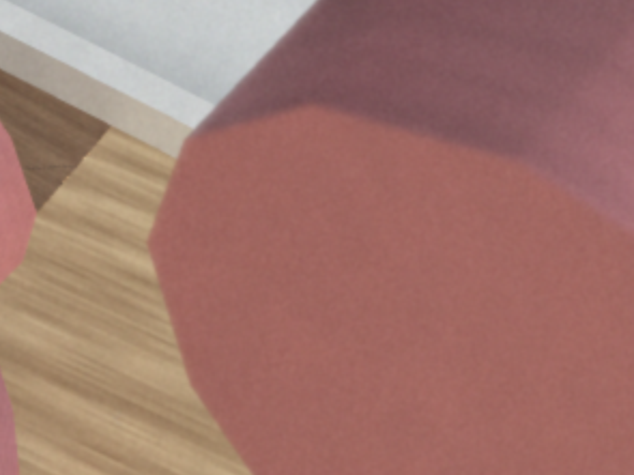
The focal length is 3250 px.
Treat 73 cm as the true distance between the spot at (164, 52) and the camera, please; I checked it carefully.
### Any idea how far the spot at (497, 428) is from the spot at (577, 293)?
Straight line: 2.7 cm.

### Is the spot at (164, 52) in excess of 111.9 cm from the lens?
no

